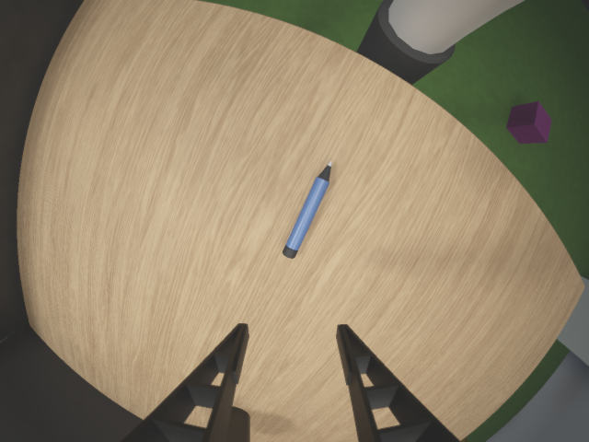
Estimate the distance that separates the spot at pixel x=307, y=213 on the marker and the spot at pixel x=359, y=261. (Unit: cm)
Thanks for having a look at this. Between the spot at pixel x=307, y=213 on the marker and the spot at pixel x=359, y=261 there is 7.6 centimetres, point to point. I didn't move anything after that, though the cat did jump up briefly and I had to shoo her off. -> 7.6 centimetres.
